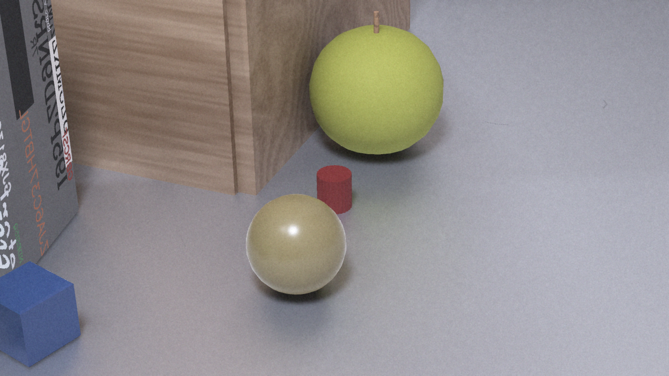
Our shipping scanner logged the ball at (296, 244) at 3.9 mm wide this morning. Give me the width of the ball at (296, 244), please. About 3.9 cm, going by the photo. Is 3.9 mm a typo?
